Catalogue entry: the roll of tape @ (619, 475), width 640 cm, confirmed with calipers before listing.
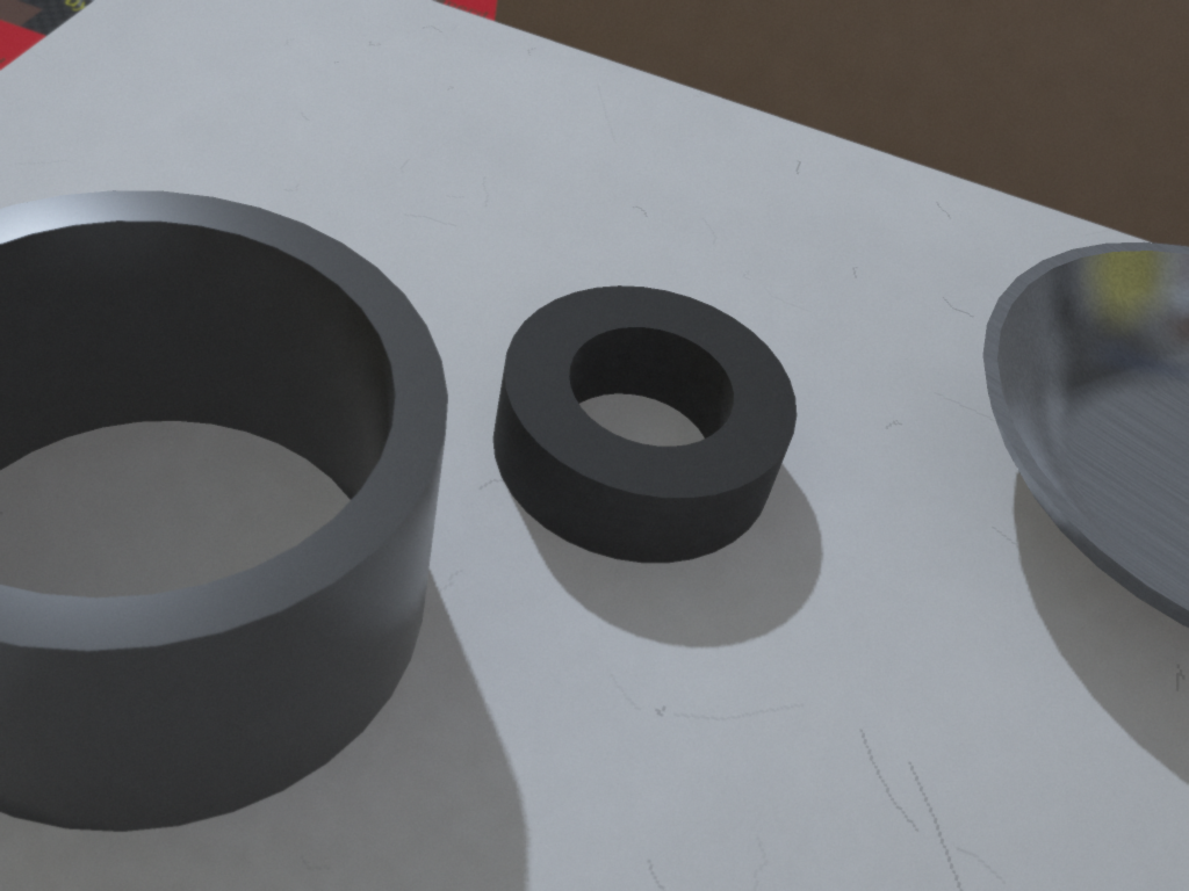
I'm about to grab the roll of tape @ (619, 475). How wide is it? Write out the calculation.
640 cm can't be right, so I'll go by the picture.
Depth: about 25.1 cm
Endpoints: (498, 401), (787, 449)
Apparent size = sqrt((787 - 498)^2 + (449 - 401)^2) = 293 px
Focal length: about 1350 px
True size = depth * apparent size / focal length = 25.1 * 293 / 1350 = 5.4 cm
